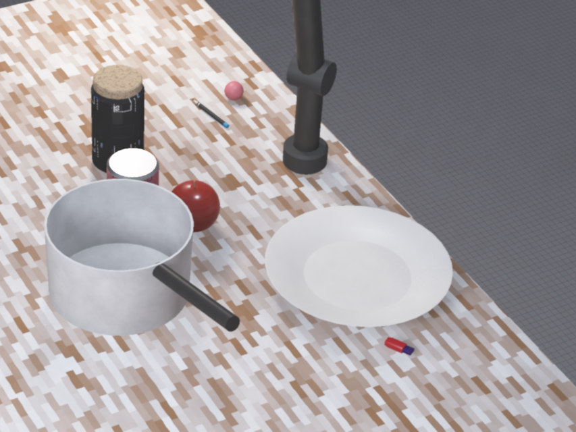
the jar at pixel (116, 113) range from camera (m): 2.56
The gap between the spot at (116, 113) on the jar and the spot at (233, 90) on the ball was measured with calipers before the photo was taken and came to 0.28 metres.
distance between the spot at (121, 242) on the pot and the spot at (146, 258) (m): 0.05
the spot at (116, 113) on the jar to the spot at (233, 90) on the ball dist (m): 0.28
